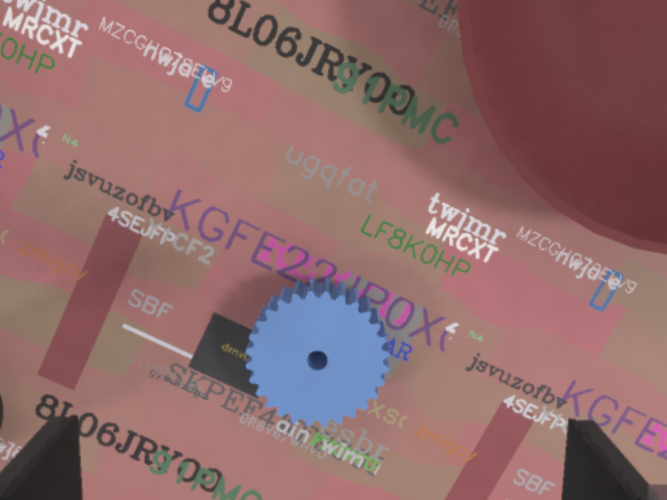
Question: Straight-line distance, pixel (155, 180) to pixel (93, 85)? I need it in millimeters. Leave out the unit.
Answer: 37

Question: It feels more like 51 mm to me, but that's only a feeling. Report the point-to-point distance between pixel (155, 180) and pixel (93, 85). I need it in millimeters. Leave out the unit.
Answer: 37

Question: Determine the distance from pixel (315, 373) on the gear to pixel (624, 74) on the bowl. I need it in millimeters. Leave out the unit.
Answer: 141

